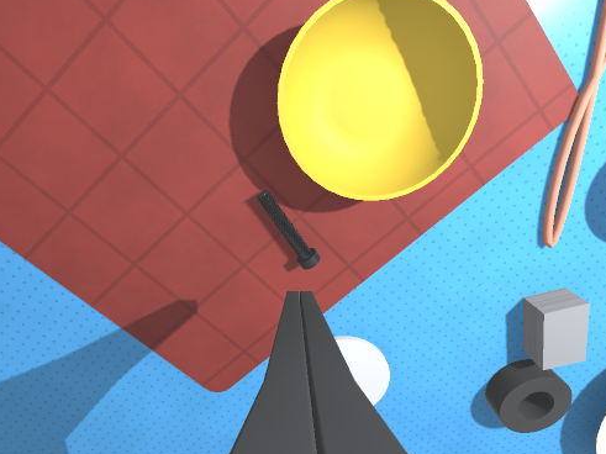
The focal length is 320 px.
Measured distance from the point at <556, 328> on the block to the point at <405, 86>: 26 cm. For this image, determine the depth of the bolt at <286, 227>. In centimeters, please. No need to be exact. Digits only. 26
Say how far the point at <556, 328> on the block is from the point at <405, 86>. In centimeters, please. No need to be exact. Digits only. 26
